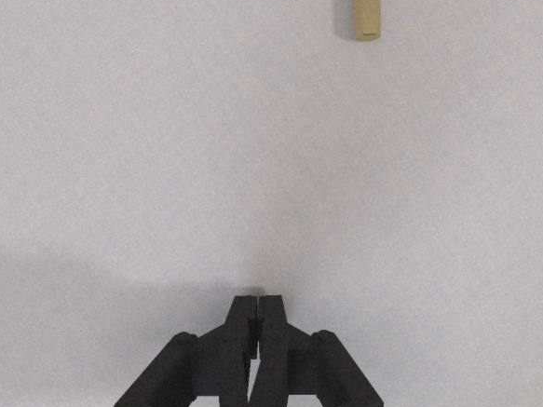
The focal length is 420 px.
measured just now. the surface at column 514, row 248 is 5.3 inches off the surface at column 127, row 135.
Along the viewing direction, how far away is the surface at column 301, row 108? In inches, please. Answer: 5.4 inches
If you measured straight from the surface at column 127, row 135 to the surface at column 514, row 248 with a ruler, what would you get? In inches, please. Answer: 5.3 inches
